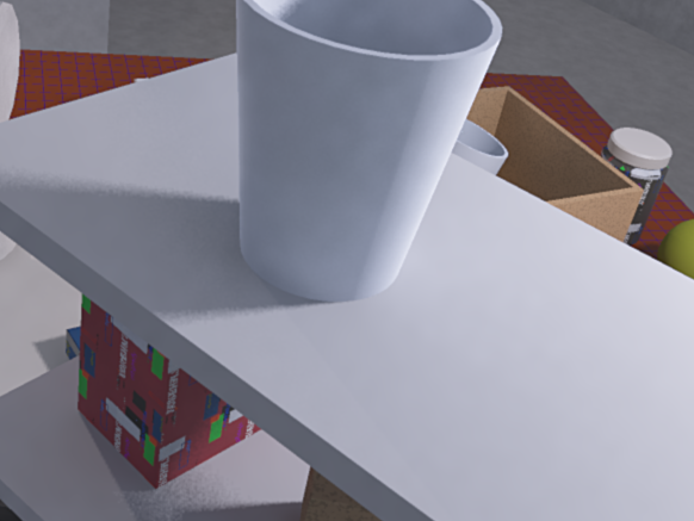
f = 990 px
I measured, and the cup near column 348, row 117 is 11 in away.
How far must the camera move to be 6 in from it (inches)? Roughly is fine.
5

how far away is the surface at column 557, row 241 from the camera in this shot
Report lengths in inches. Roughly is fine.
15

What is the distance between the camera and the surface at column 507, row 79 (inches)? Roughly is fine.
50

